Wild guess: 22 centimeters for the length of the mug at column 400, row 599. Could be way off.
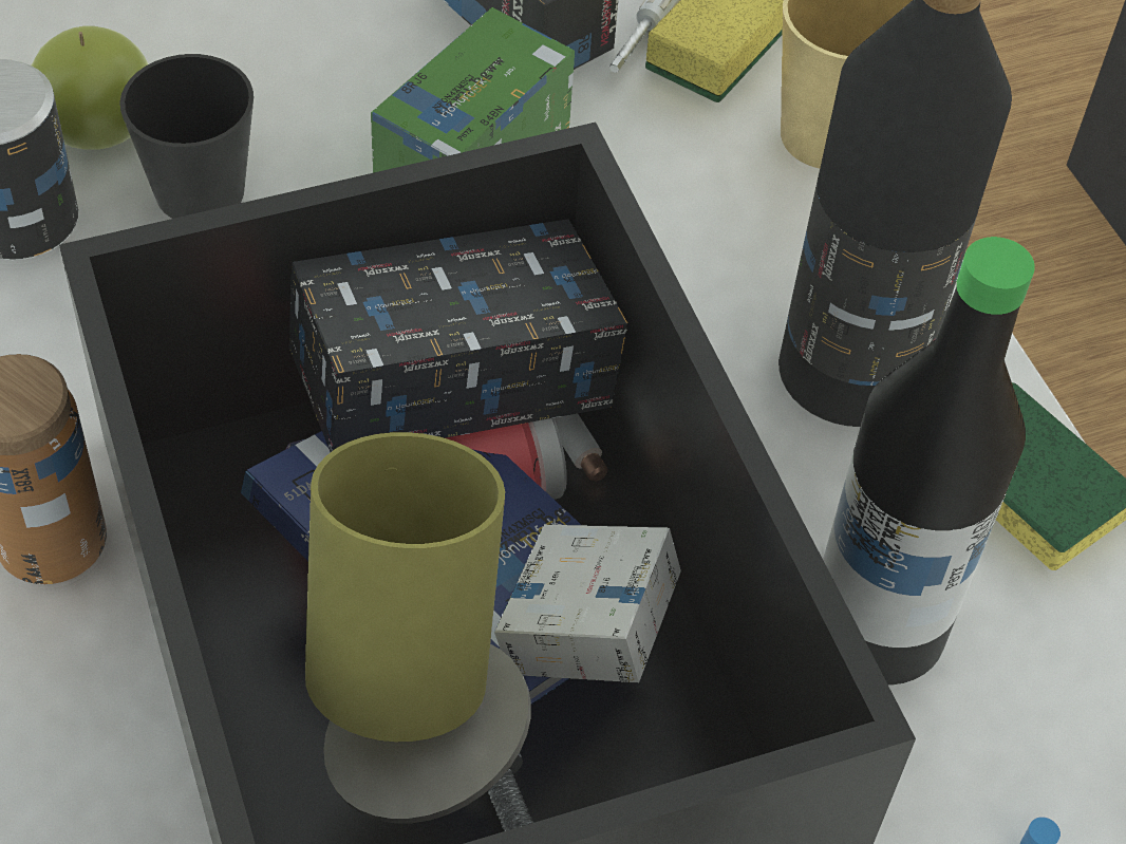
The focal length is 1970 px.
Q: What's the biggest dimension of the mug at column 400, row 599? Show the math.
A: Distance ≈ 90.1 cm
Edges: (398, 741), (409, 433)
Apparent span = √((409 − 398)² + (741 − 433)²) = 308 px
Actual span = distance × apparent span ÷ focal length = 90.1 × 308 ÷ 1970 = 14.1 cm
